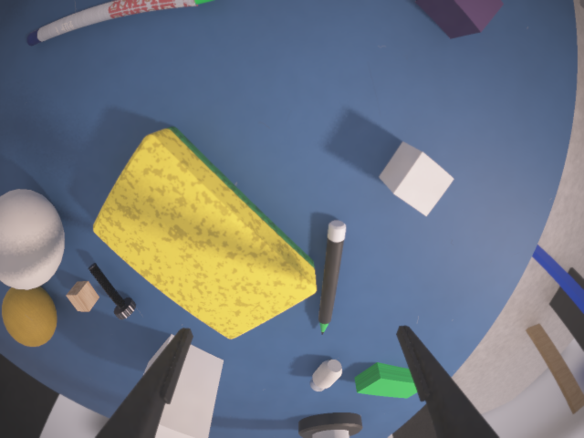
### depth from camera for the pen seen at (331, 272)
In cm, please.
13.6 centimeters.

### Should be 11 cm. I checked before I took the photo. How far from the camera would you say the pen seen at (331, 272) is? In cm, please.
11 centimeters.

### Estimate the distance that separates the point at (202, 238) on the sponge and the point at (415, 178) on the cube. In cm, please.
7.7 centimeters.

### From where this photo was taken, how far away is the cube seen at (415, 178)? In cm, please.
7.9 centimeters.

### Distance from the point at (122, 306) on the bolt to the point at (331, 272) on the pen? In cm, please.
12.3 centimeters.

